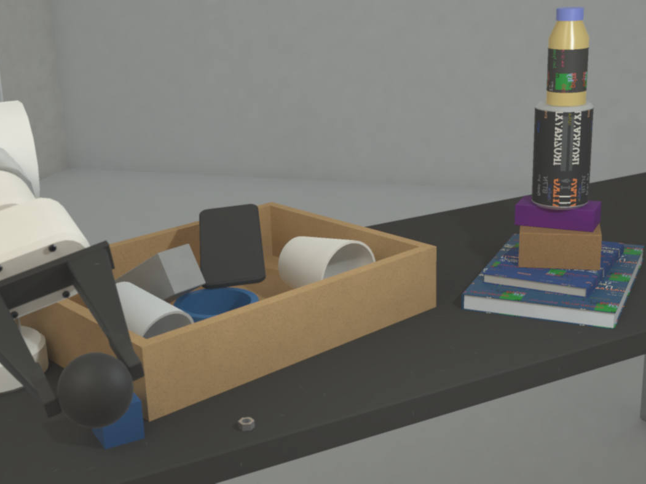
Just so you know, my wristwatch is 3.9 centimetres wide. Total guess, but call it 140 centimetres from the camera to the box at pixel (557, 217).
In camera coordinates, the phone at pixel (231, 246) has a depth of 112 centimetres.
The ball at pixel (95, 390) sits 48.3 centimetres from the camera.
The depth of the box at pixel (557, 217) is 115.7 centimetres.
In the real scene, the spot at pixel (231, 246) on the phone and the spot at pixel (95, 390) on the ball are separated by 64 centimetres, point to point.
